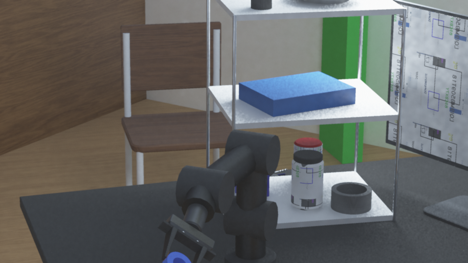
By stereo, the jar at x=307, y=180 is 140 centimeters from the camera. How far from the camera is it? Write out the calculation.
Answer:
Depth = 140.0 cm, as given
So the depth is 140.0 cm.
